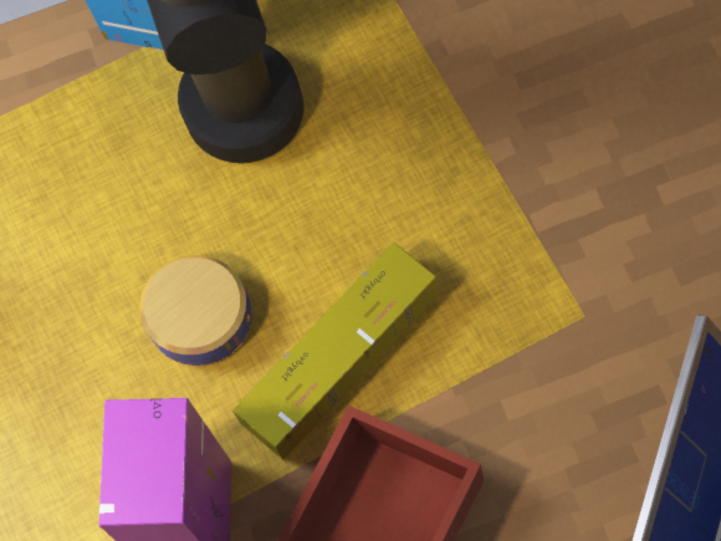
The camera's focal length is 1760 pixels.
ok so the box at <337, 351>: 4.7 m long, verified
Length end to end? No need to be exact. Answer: 4.7 m can't be right. It looks like about 0.2 m.
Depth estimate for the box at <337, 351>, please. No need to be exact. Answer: 1.4 m.
